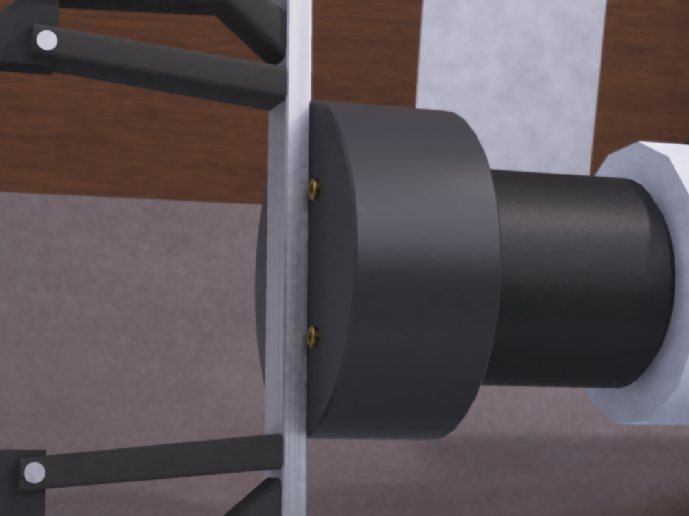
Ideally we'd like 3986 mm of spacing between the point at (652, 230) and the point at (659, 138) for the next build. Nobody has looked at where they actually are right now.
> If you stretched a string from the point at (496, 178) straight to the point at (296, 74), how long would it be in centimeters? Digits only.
5.4
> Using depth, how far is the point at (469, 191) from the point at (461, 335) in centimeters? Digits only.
3.2
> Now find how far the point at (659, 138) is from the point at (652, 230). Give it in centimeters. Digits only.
364.4
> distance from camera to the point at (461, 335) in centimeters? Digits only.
36
